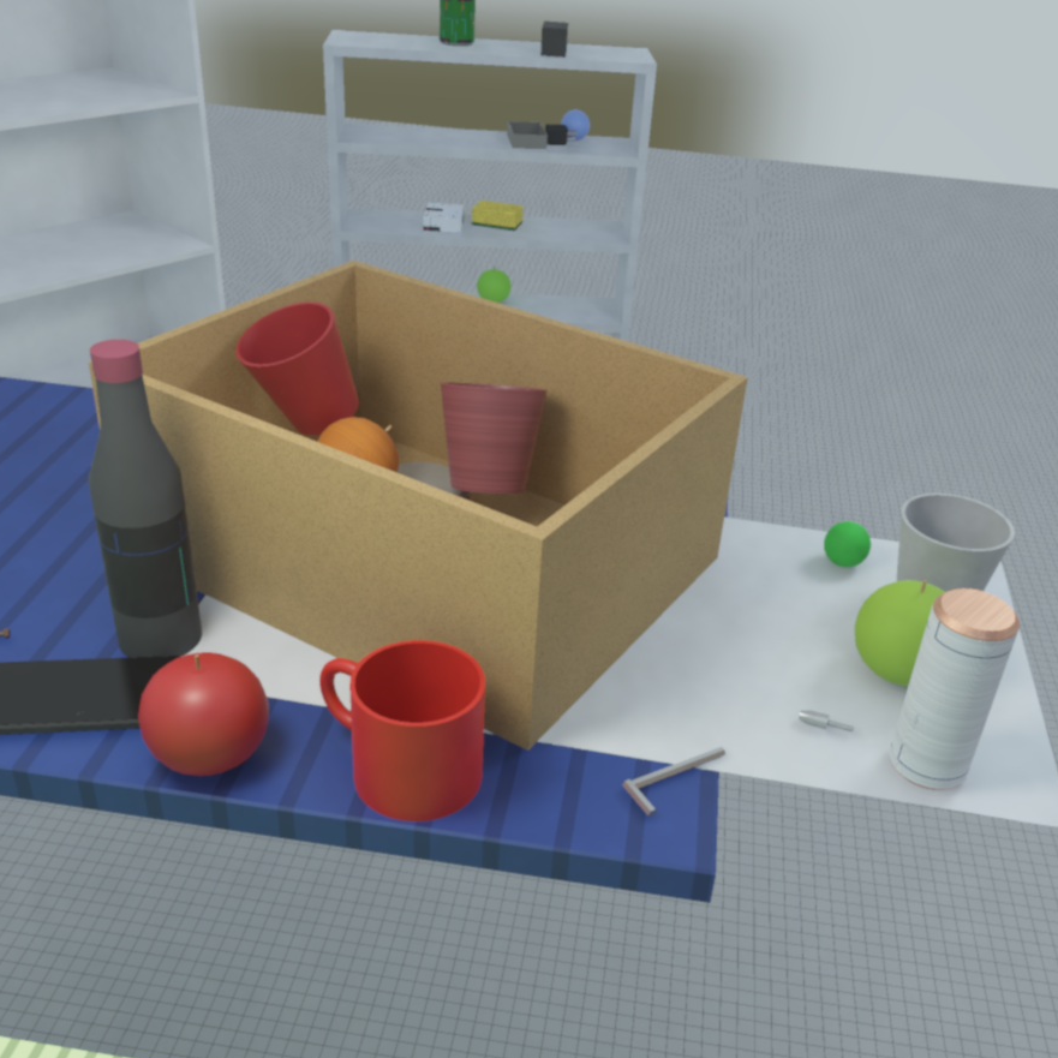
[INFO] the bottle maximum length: 9 in
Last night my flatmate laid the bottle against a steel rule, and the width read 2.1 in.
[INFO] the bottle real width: 2.1 in
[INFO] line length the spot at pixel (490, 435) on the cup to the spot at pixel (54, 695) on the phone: 13.7 in
